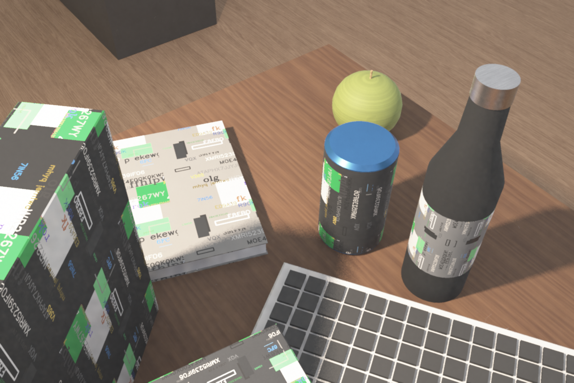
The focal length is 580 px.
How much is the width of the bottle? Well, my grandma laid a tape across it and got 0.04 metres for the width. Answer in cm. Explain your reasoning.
Real size = 4.0 cm, as given
Answer: 4.0 cm
